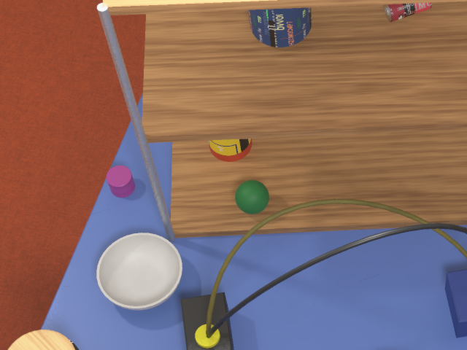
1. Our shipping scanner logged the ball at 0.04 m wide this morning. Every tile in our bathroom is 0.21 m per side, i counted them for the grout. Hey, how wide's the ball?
0.04 m
